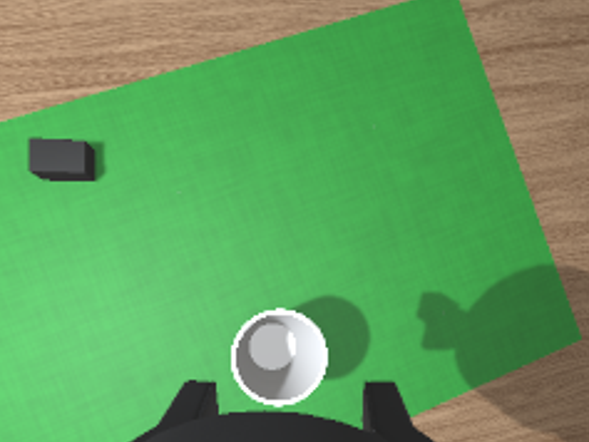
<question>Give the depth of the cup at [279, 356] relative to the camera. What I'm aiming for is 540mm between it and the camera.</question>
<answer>396mm</answer>
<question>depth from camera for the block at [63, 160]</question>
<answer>390mm</answer>
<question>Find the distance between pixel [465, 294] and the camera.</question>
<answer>431mm</answer>
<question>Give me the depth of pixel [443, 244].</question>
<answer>439mm</answer>
